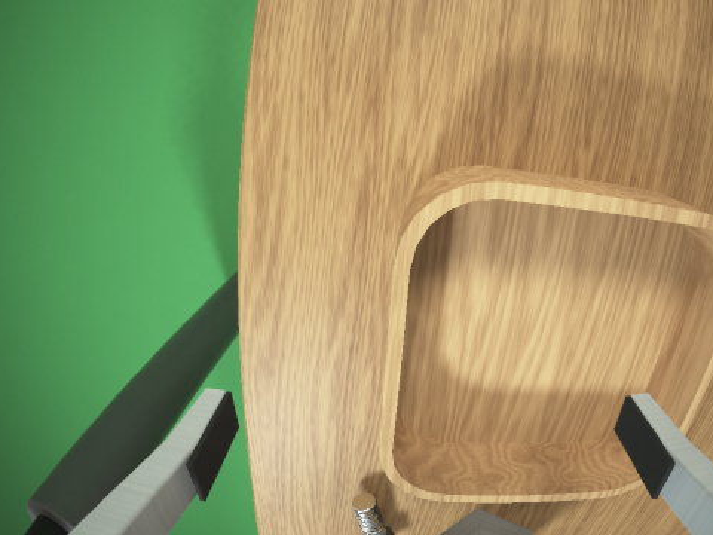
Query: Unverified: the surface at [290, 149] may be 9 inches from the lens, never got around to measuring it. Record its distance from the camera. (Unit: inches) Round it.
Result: 7
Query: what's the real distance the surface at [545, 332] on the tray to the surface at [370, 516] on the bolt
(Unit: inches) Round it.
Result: 6
